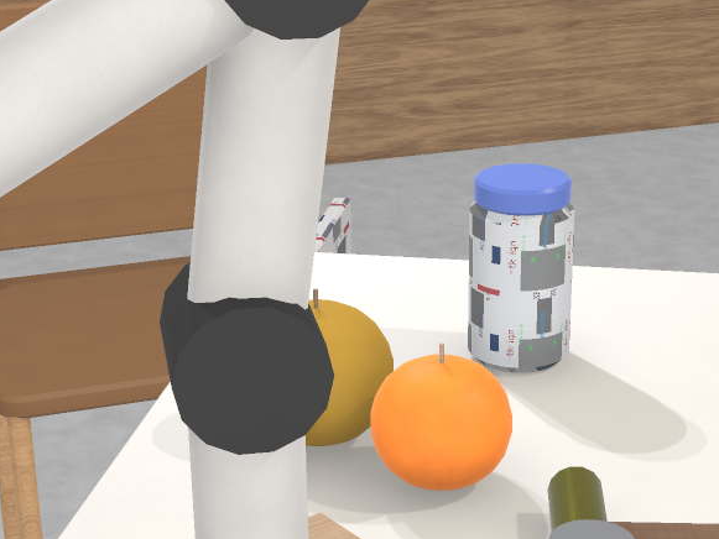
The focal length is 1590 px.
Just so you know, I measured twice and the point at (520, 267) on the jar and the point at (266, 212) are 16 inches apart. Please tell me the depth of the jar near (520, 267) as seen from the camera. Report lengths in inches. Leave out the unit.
36
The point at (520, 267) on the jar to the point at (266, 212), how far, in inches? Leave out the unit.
16
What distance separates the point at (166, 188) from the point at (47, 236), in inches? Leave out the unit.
7
